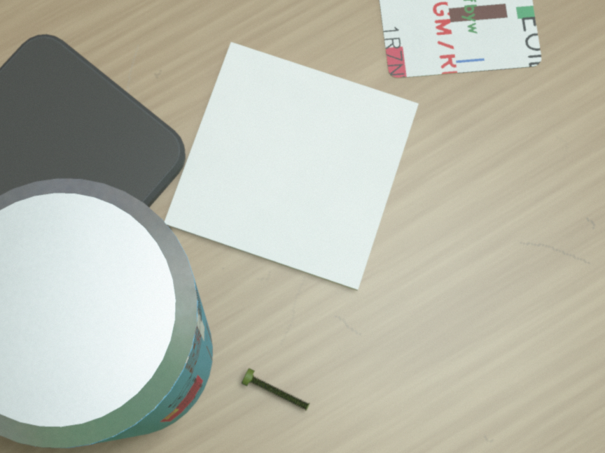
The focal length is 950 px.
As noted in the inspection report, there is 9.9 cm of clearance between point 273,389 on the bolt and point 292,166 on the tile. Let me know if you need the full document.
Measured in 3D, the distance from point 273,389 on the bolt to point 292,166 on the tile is 9.9 cm.
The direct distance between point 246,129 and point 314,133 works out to 3 cm.
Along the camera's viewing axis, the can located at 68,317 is 23.5 cm out.
